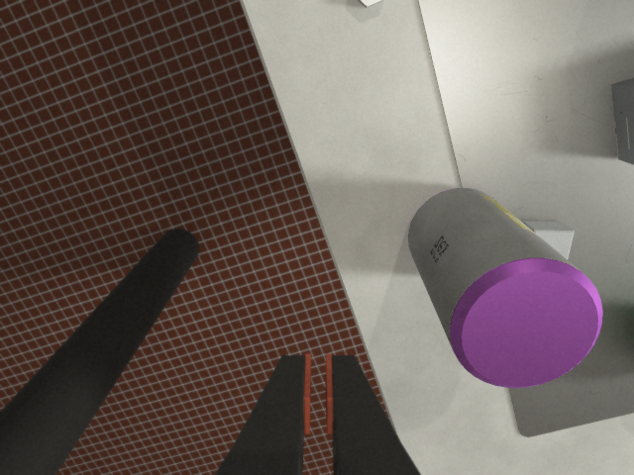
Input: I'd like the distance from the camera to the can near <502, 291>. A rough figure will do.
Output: The can near <502, 291> has a depth from the camera of 19 centimeters.
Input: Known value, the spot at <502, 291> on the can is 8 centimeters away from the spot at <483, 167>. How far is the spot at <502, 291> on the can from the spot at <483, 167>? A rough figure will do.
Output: A string stretched from the spot at <502, 291> on the can to the spot at <483, 167> would measure 8 centimeters.
